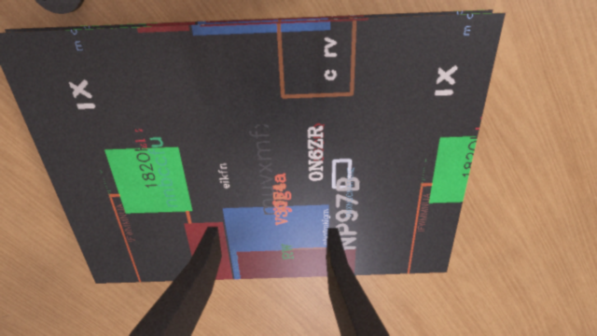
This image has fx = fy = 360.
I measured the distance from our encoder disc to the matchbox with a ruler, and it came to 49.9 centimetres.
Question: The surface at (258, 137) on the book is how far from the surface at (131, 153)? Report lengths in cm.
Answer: 6.3 centimetres

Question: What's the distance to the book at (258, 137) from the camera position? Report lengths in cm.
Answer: 17.4 centimetres

